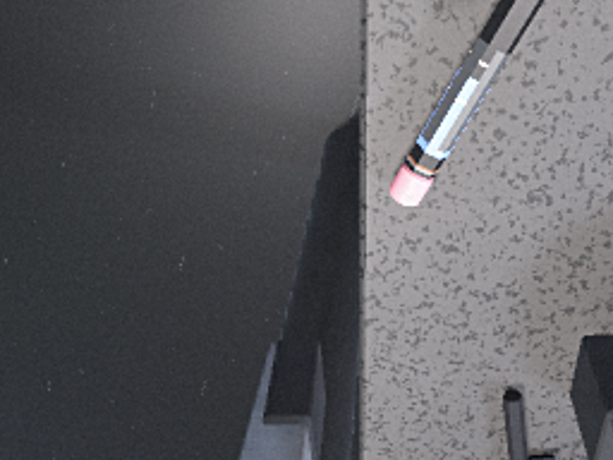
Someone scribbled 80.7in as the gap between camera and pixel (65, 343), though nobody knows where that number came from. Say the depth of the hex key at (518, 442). approximately 10.1in
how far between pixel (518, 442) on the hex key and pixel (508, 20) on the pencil approximately 6.5in
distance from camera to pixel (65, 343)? approximately 59.4in
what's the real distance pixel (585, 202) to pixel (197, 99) approximately 40.2in
